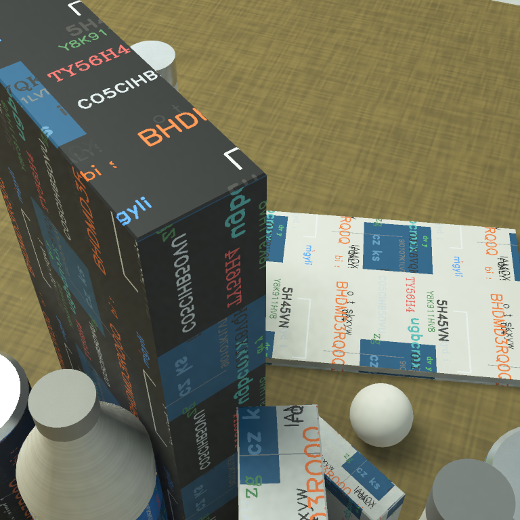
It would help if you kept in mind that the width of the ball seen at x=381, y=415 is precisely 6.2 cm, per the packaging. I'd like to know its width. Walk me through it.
Physical span: about 6.2 cm, as given
So the width is 6.2 cm.
